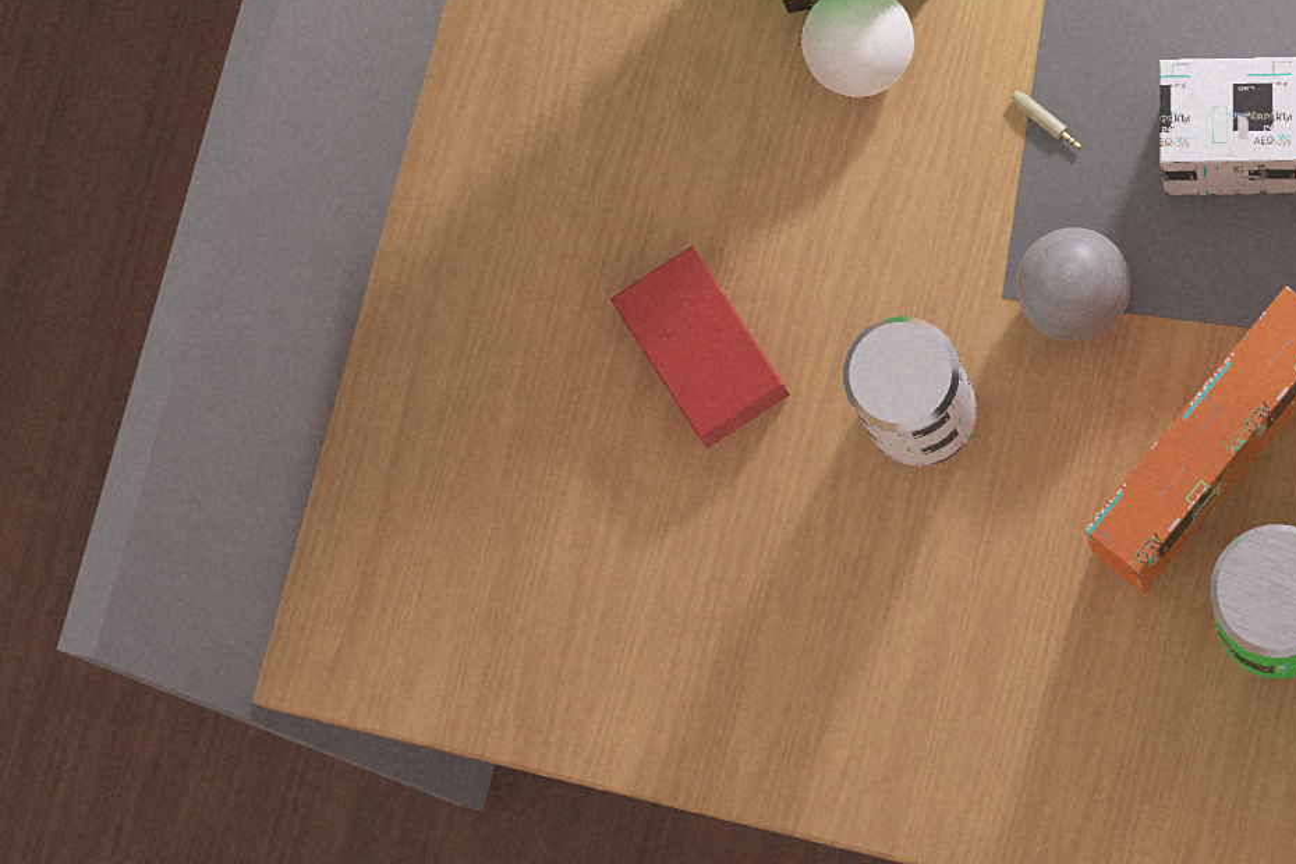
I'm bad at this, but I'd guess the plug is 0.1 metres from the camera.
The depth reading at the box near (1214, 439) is 2.19 metres.
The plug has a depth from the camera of 2.32 metres.
